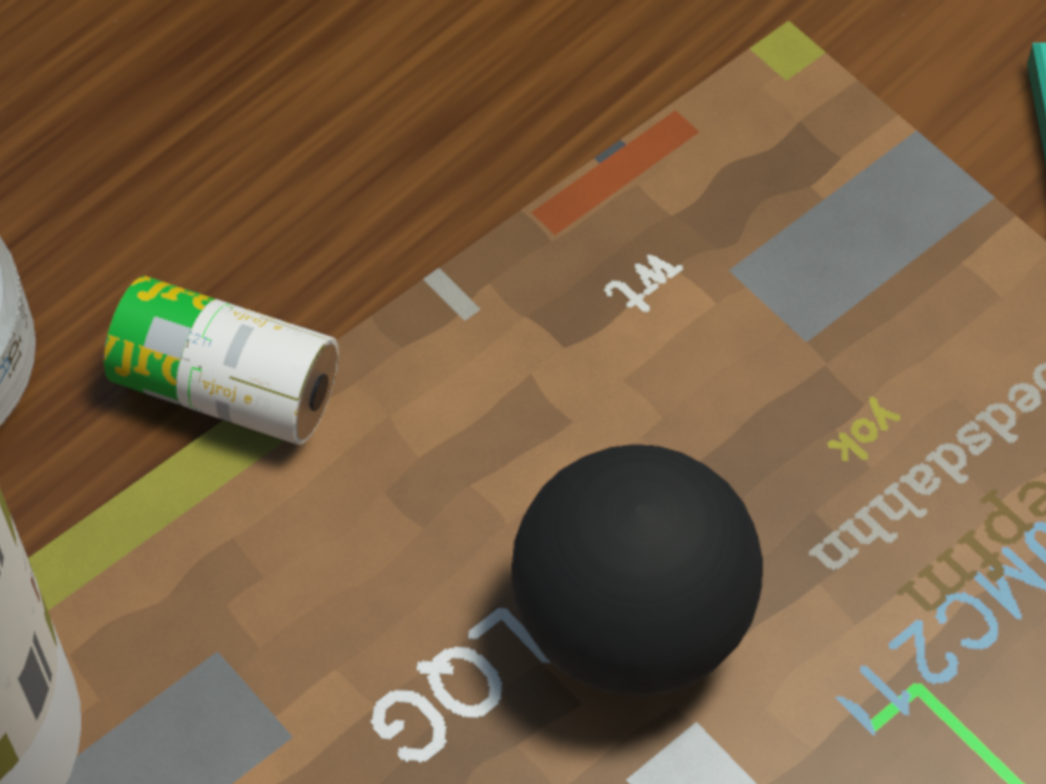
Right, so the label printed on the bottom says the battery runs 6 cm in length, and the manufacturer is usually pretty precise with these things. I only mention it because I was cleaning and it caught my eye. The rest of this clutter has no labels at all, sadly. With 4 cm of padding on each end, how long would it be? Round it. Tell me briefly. That comes to 14 cm.
